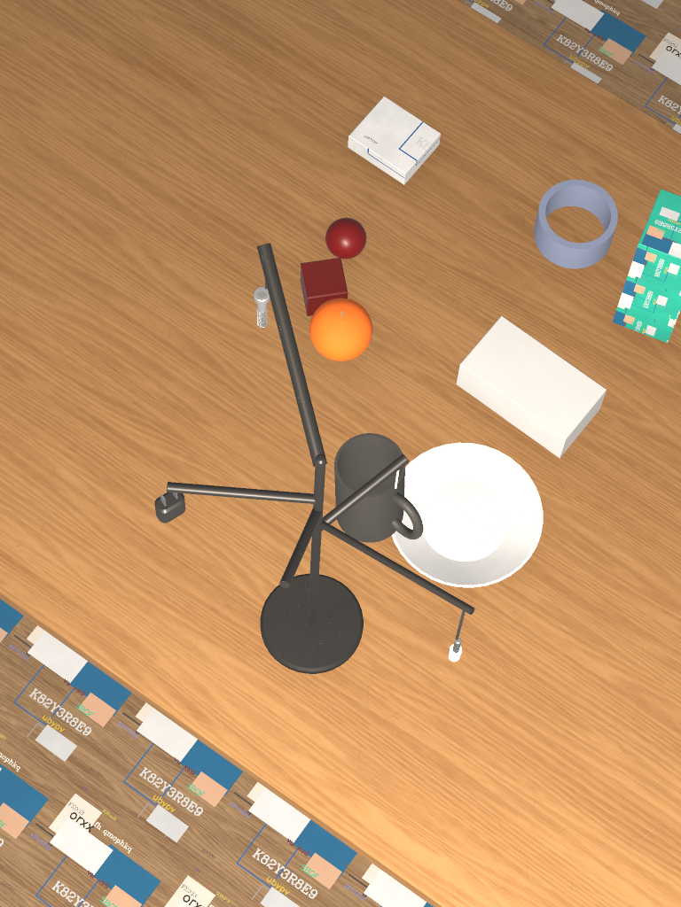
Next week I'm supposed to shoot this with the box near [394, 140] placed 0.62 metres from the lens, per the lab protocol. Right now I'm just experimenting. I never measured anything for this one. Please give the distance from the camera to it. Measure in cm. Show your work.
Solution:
Real size: about 8.8 cm
Opposite edges: (364, 119), (425, 161)
Apparent size = sqrt((425 - 364)^2 + (161 - 119)^2) = 74 px
Focal length: about 2110 px
Distance = focal length * real size / apparent size = 2110 * 8.8 / 74 = 250.9 cm
